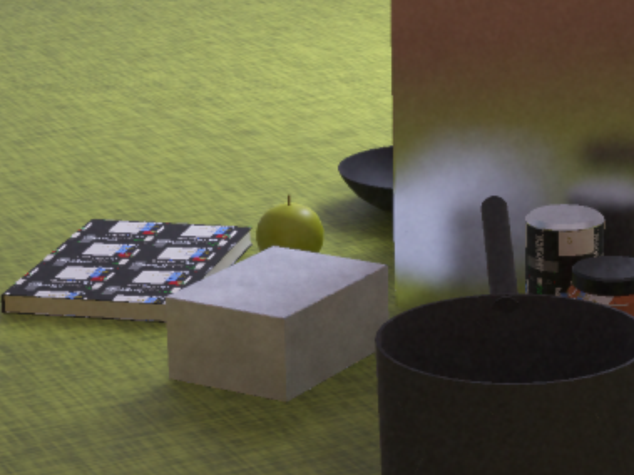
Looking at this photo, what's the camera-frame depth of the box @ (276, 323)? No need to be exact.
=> The camera depth at the box @ (276, 323) is 202 cm.
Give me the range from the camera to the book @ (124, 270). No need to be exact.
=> The camera is separated from the book @ (124, 270) by 232 cm.
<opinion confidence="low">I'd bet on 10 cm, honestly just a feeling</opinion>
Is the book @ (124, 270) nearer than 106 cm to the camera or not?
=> No
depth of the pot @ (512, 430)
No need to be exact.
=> The camera sees the pot @ (512, 430) at a depth of 174 cm.
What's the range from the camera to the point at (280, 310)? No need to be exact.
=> The point at (280, 310) sits 203 cm from the camera.
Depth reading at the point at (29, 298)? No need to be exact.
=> The point at (29, 298) is at a depth of 226 cm.
